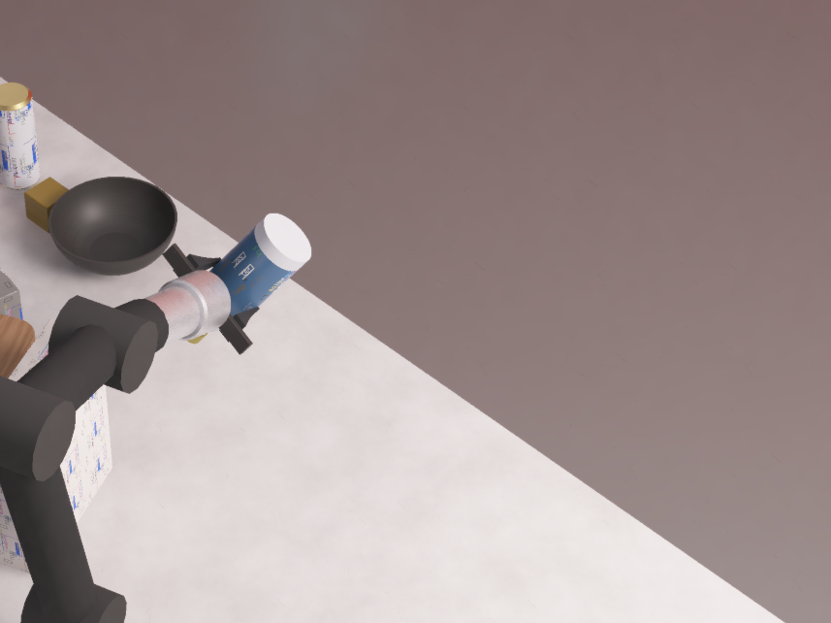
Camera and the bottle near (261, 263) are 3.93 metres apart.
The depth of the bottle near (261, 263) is 3.93 metres.
